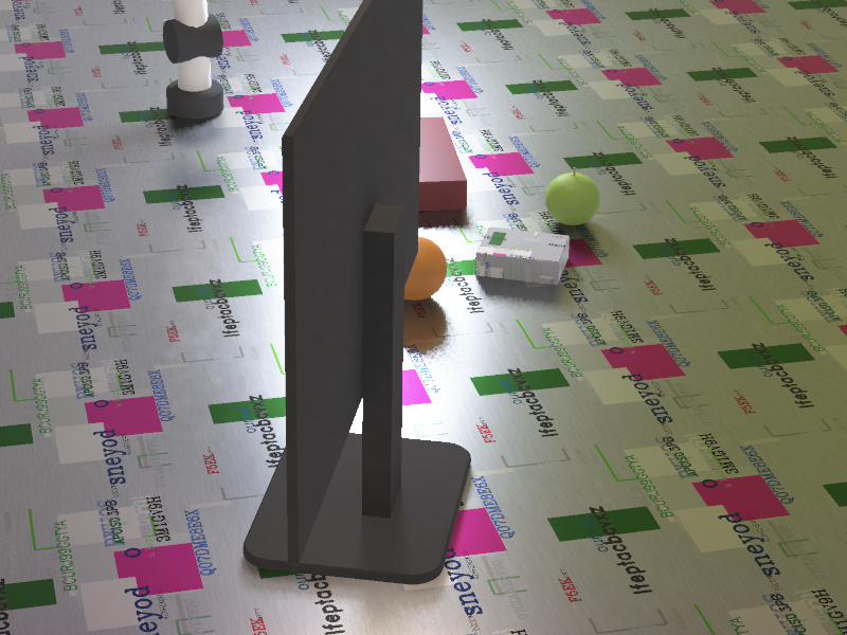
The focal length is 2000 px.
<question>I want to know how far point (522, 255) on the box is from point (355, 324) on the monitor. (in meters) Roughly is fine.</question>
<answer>0.6 m</answer>
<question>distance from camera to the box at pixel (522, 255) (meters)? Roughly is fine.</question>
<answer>2.2 m</answer>
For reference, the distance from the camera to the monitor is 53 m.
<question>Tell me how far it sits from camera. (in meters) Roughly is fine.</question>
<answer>Roughly 1.6 m. The 53 m figure must have the wrong number or unit.</answer>
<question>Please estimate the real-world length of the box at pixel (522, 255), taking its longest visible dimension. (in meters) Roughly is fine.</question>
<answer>0.1 m</answer>
